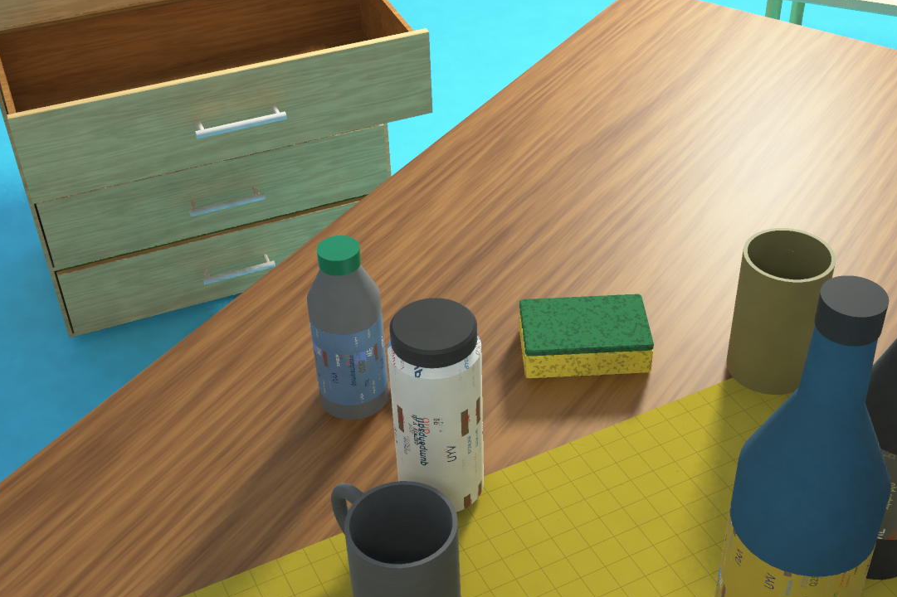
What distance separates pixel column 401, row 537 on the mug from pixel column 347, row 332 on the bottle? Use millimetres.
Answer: 156
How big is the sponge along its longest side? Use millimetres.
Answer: 101
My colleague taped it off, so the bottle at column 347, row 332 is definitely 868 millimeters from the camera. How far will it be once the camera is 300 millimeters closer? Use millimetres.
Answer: 568
